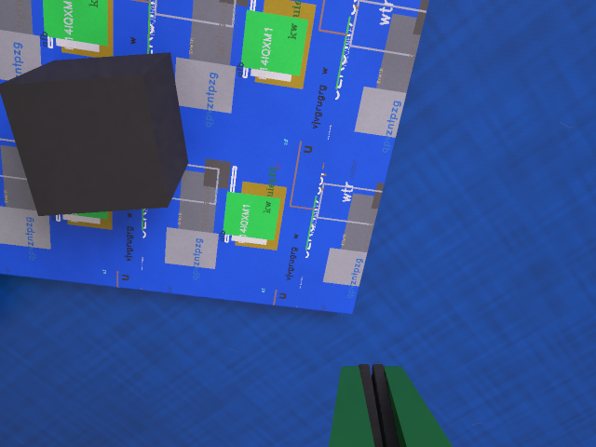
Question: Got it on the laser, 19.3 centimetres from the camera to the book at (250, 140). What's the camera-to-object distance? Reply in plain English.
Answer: The depth is 19.3 centimetres.

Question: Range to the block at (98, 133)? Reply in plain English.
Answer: 15 centimetres from the camera.

